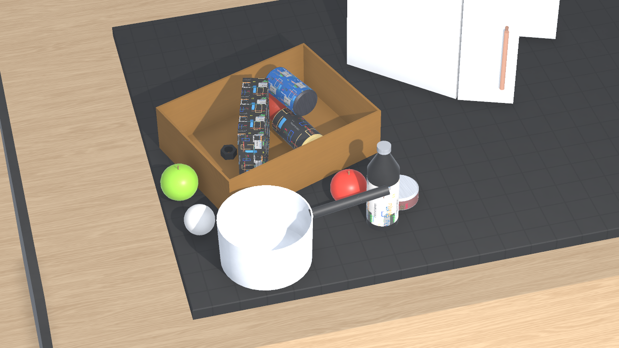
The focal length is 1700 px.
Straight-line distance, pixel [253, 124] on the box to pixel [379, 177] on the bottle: 1ft.
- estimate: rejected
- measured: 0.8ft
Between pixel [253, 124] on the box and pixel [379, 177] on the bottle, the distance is 0.8ft.
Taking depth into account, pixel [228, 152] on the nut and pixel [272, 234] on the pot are 0.7ft apart.
